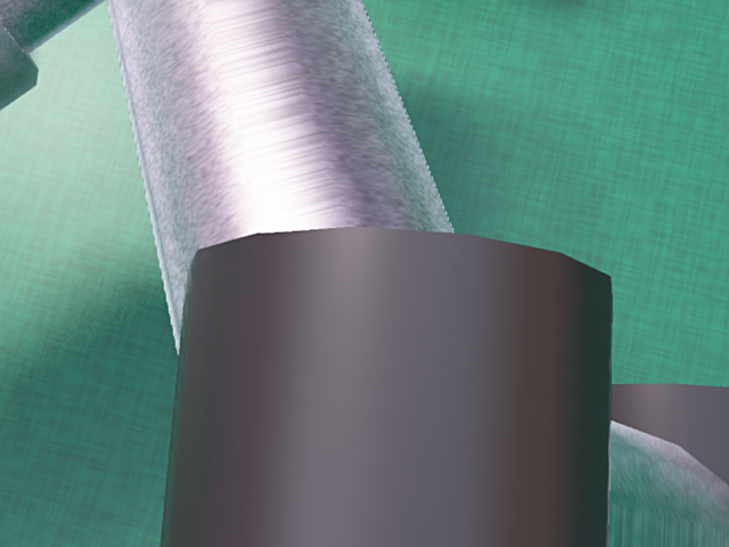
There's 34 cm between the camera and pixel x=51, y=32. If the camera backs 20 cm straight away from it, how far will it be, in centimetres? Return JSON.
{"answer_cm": 54}
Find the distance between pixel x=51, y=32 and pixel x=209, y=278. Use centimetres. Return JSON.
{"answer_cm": 16.6}
